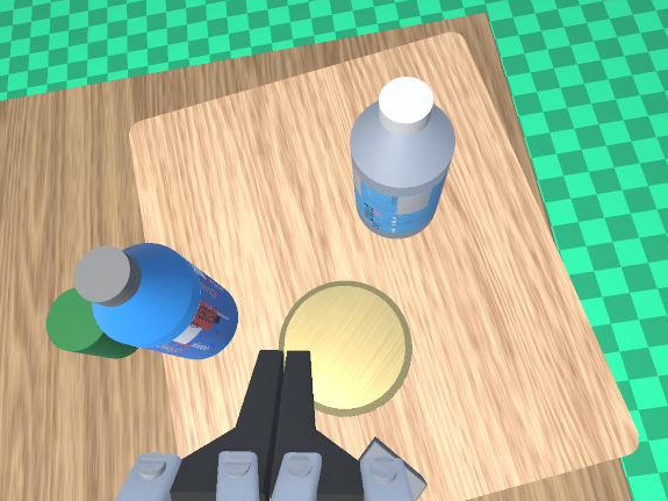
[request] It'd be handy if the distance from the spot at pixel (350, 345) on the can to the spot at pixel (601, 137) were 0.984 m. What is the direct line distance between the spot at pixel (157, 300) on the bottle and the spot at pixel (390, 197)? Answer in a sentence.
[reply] My estimate is 0.156 m.
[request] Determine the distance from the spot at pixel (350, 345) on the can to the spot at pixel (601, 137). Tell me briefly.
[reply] Somewhere around 1.105 m.
